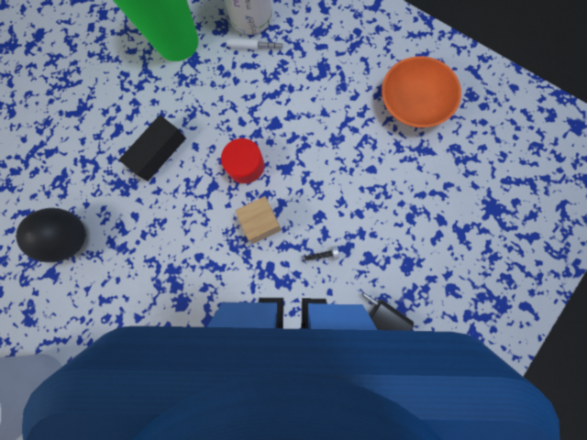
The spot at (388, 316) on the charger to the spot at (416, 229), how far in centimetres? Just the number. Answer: 9.8
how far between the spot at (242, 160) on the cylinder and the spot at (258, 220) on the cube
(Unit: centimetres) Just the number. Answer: 6.8
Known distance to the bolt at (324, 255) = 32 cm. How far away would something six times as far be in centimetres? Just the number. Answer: 192
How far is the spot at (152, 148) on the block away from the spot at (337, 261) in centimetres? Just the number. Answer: 23.4
